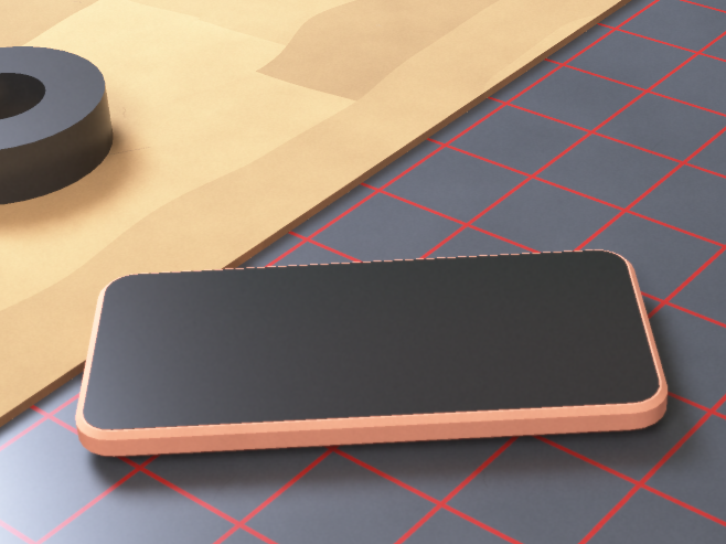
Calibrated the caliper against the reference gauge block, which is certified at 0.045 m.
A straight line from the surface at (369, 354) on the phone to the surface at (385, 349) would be 0.005 m long.
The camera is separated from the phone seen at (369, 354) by 0.415 m.
